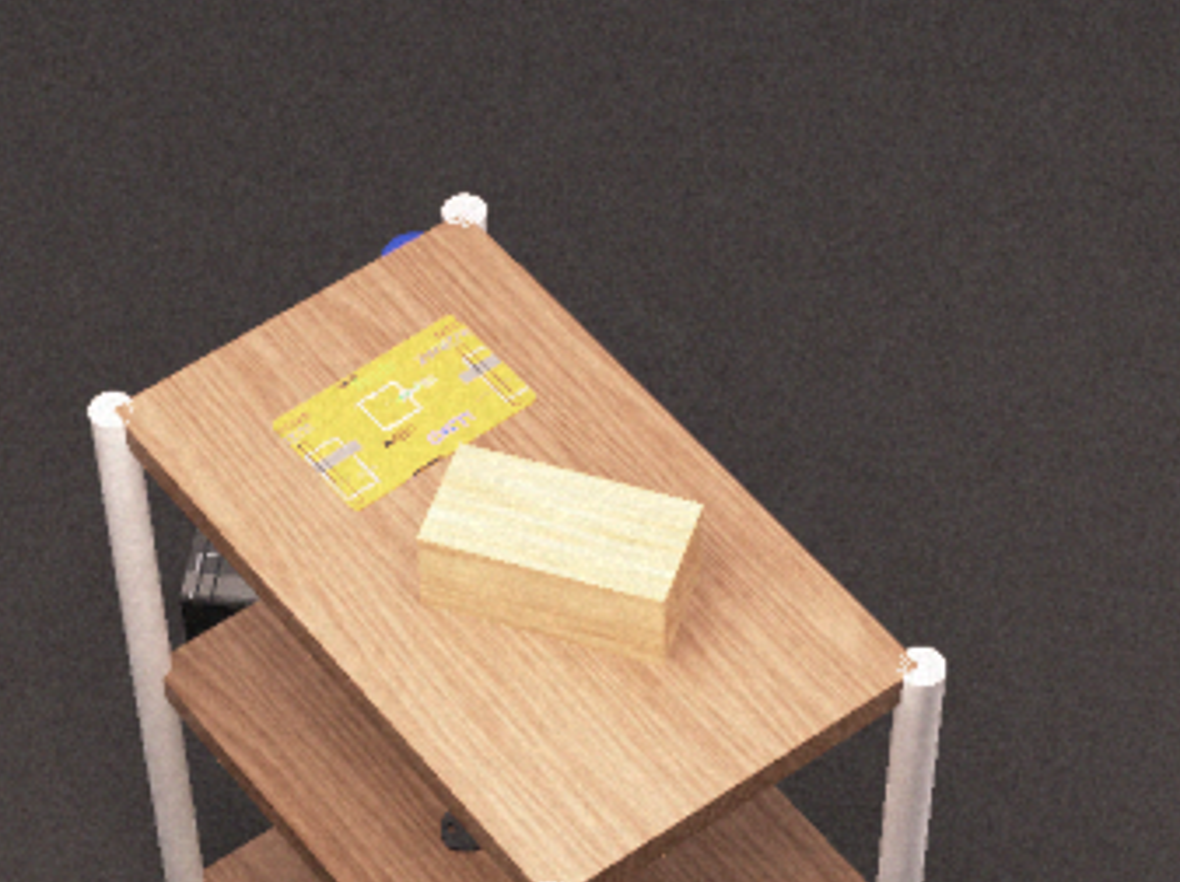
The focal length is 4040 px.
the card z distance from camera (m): 1.51
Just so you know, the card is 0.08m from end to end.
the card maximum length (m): 0.08
